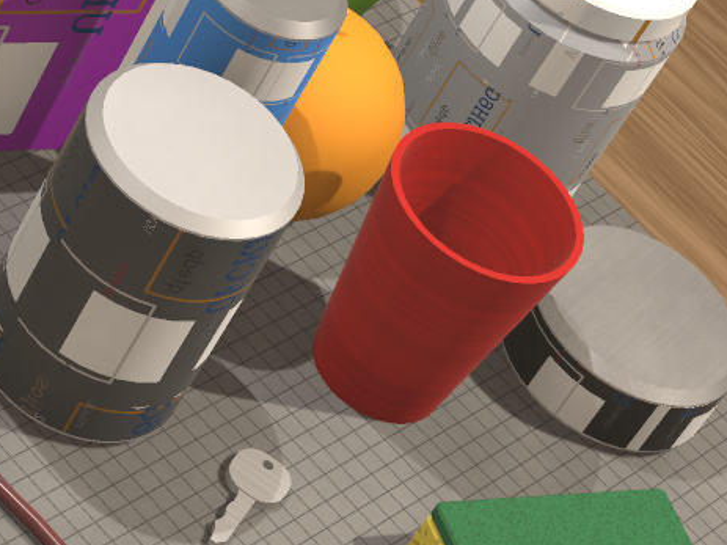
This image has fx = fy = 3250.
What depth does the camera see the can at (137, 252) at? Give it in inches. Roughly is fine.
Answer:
39 in
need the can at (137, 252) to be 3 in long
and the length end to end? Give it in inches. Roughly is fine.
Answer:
5 in
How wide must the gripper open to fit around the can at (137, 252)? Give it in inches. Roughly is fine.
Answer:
3 in
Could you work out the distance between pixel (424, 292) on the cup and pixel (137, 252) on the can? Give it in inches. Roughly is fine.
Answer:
5 in
